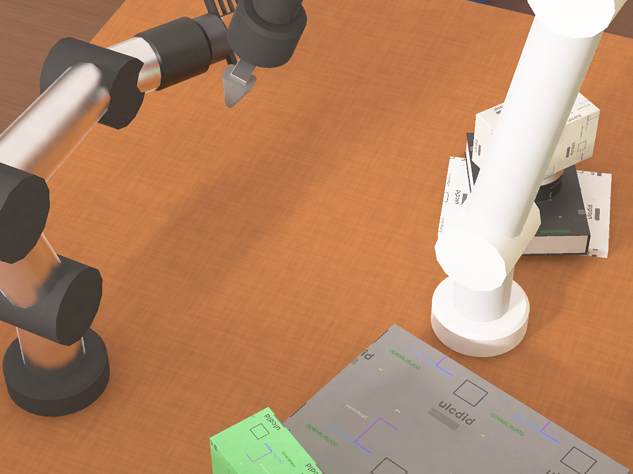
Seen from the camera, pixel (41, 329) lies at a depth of 1.44 m.
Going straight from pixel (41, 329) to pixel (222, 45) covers 0.46 m.
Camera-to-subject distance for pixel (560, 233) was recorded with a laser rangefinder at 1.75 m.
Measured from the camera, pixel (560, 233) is 1.75 m away.
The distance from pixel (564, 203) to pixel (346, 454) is 0.47 m.
